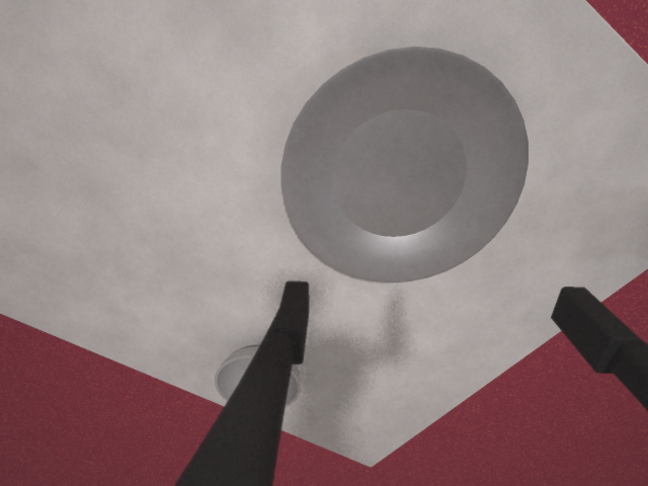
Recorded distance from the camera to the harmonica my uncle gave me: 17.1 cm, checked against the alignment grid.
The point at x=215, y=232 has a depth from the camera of 33 cm.
